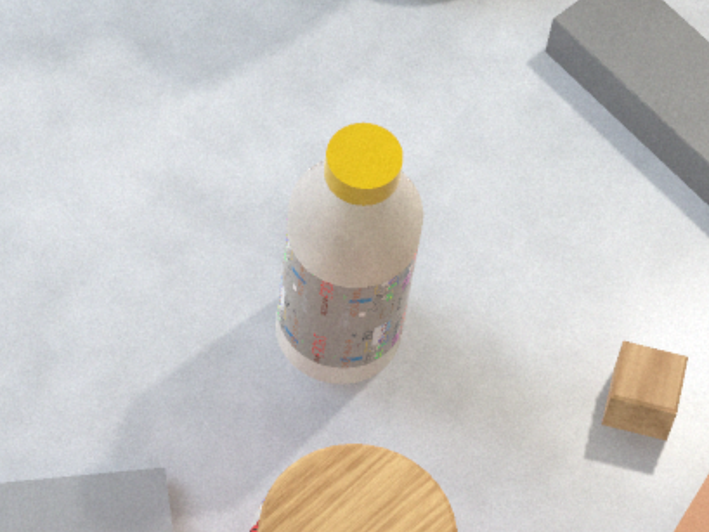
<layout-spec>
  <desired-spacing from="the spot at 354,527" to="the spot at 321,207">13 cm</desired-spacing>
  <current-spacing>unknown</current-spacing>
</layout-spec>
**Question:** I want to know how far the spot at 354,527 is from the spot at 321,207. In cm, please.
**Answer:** 14.6 centimeters

